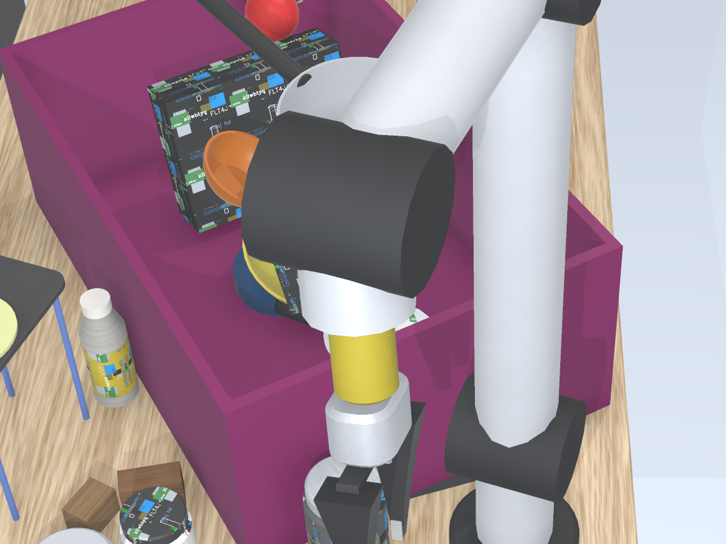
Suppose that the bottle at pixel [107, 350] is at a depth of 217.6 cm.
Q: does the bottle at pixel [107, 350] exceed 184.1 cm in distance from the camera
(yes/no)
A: yes
